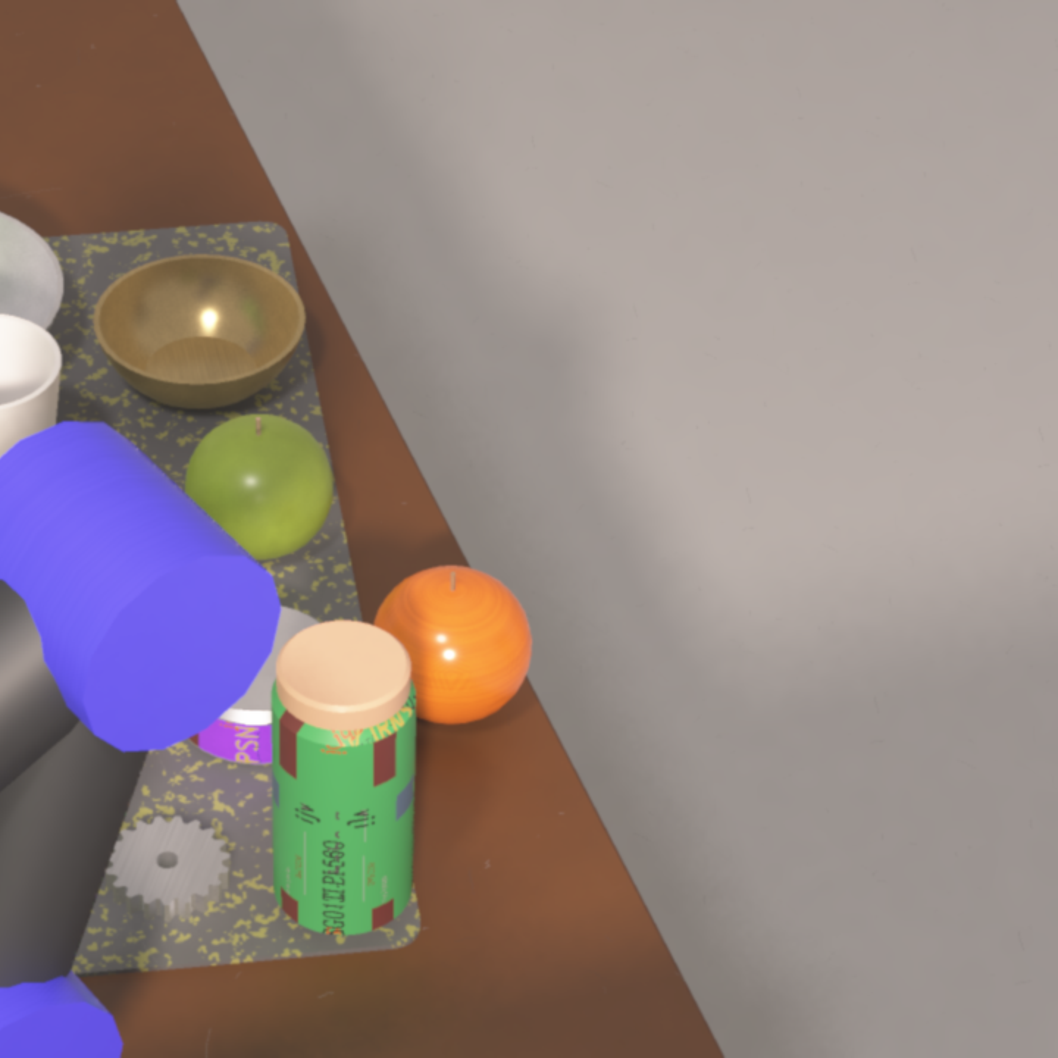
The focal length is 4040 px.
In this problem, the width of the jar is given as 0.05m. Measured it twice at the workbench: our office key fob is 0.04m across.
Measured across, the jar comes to 0.05m.
